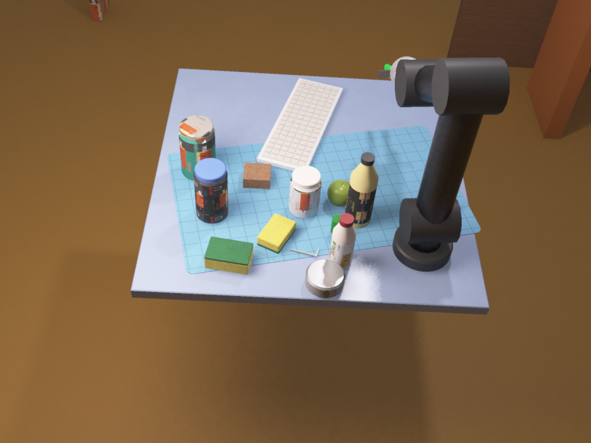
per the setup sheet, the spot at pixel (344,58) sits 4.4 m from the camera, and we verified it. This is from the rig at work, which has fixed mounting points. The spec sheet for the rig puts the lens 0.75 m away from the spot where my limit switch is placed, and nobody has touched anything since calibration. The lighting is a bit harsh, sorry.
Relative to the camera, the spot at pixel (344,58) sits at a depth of 4.4 m.
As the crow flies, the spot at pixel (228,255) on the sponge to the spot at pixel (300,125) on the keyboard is 0.6 m.
